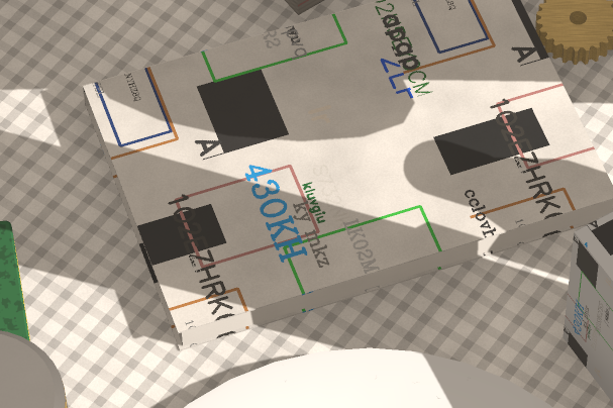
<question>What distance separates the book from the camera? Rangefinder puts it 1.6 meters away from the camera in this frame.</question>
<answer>That's given as 1.6 meters.</answer>
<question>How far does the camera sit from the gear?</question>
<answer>The camera is 1.7 meters from the gear.</answer>
